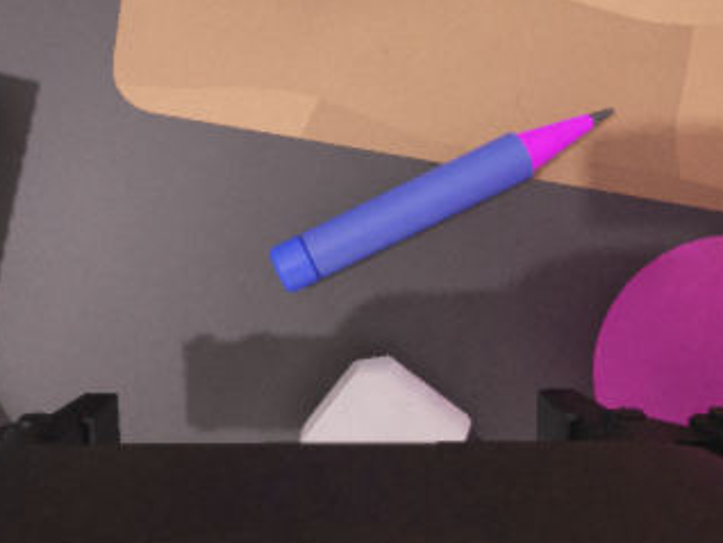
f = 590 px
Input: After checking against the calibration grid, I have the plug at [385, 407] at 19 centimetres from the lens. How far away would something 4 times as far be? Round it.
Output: Going by the figure you gave, it's 76 centimetres.
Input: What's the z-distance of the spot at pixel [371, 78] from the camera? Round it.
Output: Seen from the camera, the spot at pixel [371, 78] lies at a depth of 19 centimetres.
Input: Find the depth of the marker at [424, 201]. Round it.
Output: Measured from the camera, the marker at [424, 201] is 18 centimetres away.
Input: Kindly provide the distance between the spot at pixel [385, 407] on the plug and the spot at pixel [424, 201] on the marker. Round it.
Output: A straight line from the spot at pixel [385, 407] on the plug to the spot at pixel [424, 201] on the marker would be 7 centimetres long.
